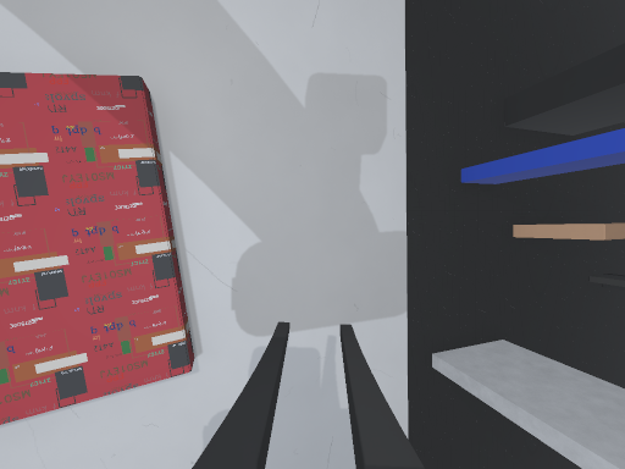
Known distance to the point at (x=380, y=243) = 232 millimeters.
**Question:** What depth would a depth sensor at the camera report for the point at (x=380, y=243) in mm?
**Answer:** It's 232 millimeters away.

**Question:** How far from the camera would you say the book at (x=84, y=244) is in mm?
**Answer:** The depth is 152 millimeters.

